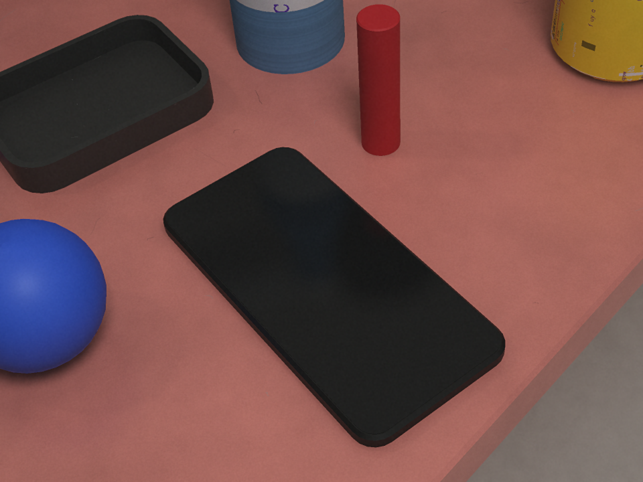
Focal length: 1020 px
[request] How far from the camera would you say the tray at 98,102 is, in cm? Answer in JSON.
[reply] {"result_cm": 52.9}
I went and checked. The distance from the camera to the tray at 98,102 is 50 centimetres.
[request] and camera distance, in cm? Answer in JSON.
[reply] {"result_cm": 50}
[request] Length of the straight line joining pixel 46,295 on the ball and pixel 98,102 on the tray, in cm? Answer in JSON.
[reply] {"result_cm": 16.4}
